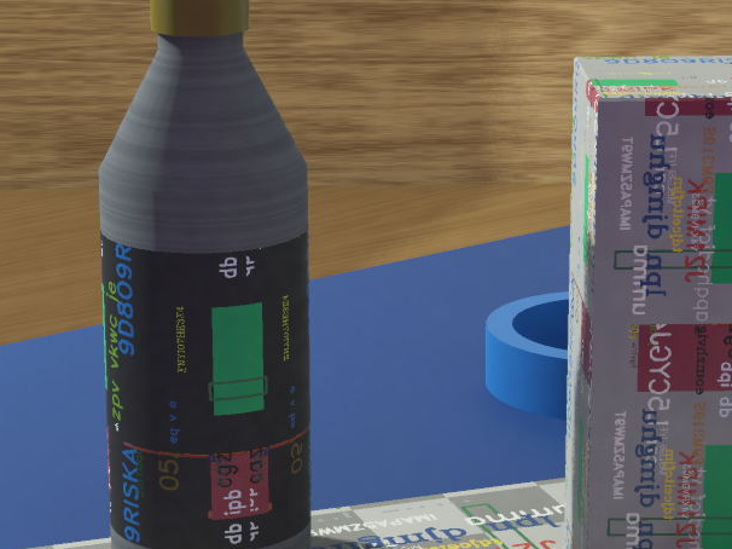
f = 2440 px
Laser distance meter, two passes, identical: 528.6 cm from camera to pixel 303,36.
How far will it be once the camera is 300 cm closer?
That would be 228.6 cm.
